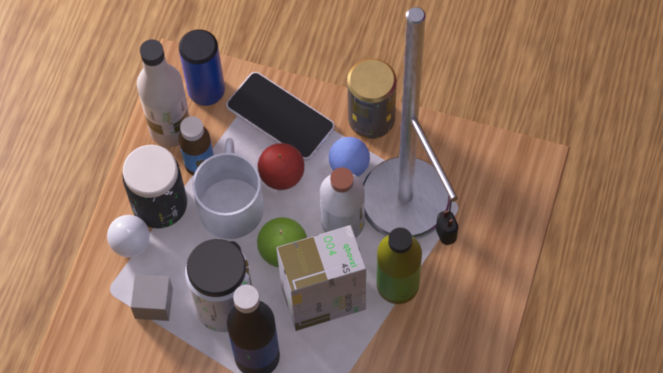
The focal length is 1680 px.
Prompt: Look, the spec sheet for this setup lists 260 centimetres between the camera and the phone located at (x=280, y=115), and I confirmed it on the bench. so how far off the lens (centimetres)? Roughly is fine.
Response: 260 centimetres

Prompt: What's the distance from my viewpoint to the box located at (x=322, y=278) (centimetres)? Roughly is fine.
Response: 232 centimetres

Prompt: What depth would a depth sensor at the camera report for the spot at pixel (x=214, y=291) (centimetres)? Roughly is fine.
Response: 232 centimetres

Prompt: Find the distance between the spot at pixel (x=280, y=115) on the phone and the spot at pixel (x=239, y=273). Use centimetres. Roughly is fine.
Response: 36 centimetres

